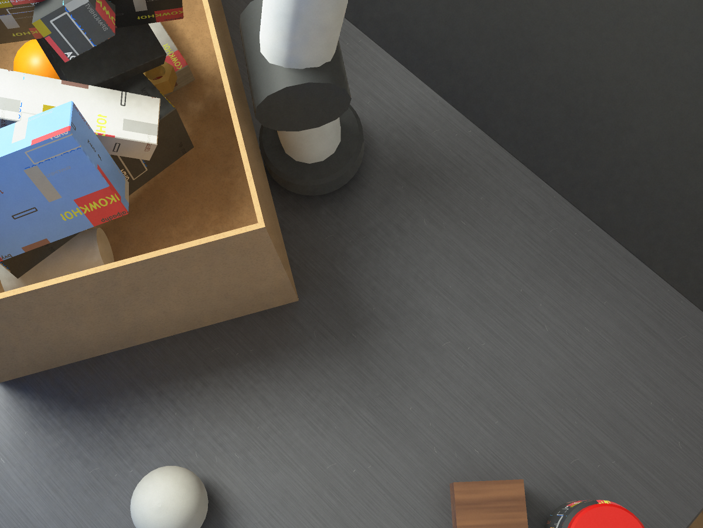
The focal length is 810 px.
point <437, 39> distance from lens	1367mm
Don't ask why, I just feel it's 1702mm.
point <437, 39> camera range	1367mm
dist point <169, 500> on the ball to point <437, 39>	942mm
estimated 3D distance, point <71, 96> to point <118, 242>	197mm
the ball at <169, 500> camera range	684mm
